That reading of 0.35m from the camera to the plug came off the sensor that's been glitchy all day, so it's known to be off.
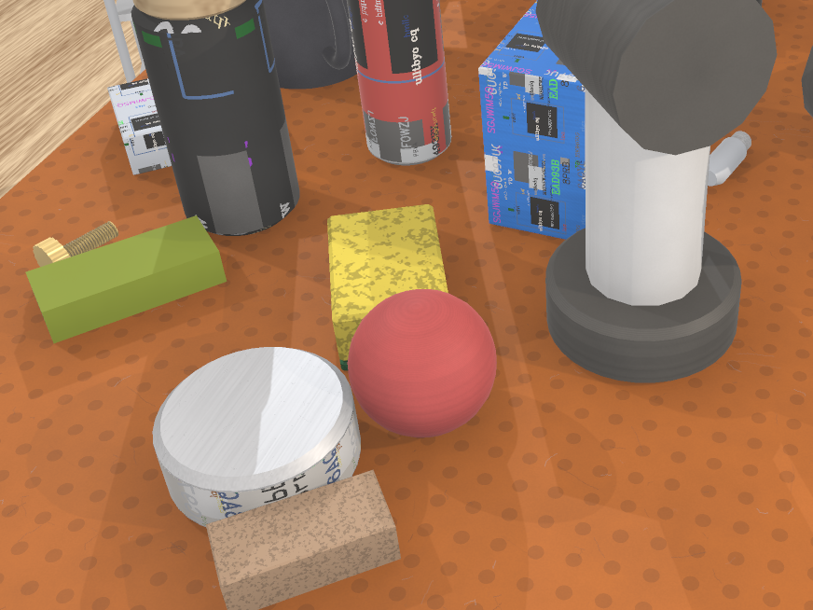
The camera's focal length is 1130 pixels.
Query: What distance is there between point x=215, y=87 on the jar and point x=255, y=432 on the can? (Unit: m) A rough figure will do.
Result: about 0.2m
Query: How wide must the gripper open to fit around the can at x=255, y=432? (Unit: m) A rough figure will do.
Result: about 0.08m
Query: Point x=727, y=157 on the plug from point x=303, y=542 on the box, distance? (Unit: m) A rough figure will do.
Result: about 0.35m
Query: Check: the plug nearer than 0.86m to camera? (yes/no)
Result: yes
